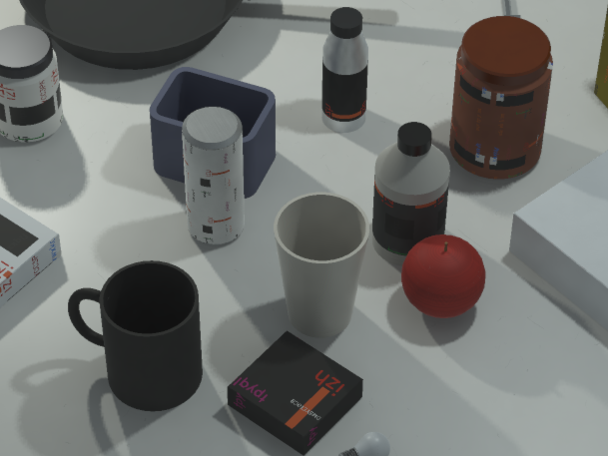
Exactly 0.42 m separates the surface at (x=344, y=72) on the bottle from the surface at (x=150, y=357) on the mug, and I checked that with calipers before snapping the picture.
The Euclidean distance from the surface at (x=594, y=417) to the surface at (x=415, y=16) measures 0.59 m.
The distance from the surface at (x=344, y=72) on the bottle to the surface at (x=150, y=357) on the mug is 0.42 m.
